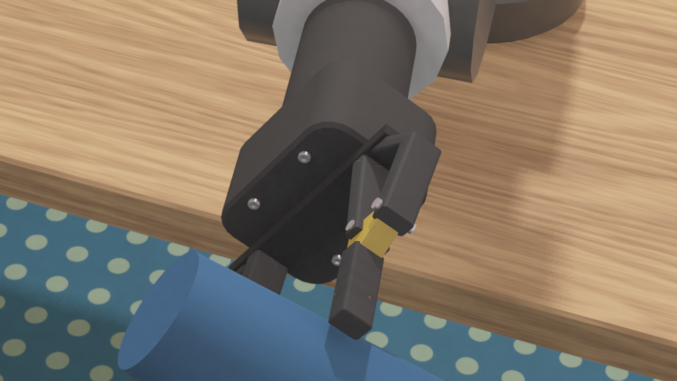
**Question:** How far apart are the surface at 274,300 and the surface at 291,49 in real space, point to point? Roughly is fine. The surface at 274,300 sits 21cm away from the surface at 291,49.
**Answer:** 21cm

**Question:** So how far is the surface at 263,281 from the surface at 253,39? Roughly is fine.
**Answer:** approximately 18cm

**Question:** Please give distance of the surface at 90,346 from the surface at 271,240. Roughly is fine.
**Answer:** approximately 136cm

